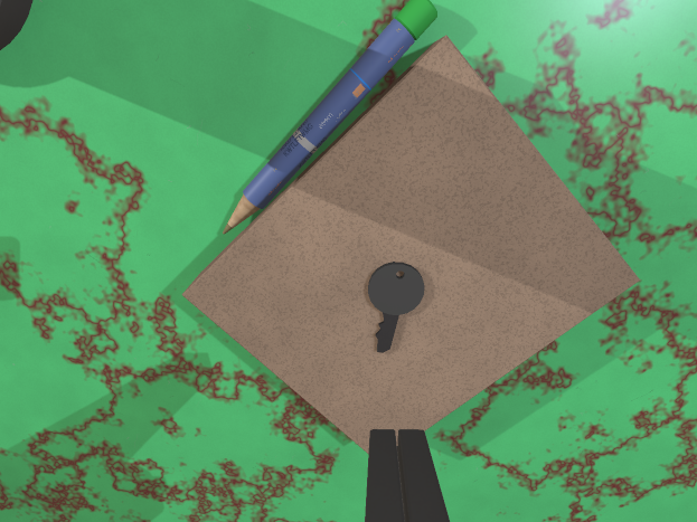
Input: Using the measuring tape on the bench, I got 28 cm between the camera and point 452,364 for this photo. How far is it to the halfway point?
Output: Going by the figure you gave, it's 14 cm.
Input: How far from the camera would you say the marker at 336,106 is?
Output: Depth: 24.7 cm.
